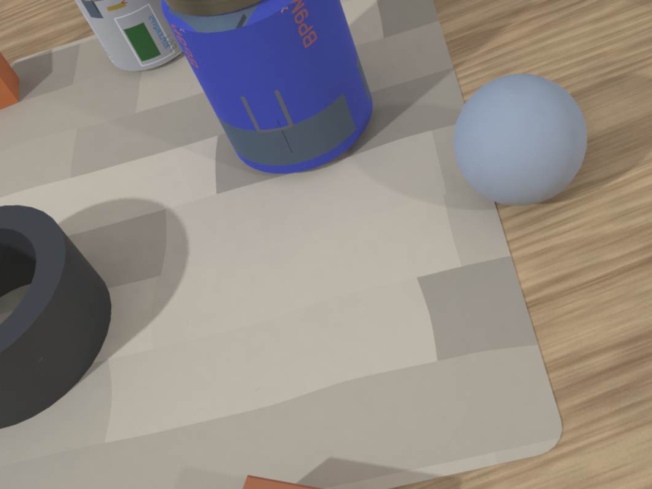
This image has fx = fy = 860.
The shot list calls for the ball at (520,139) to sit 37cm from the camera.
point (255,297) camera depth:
43.7cm
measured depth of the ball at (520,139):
37.8cm
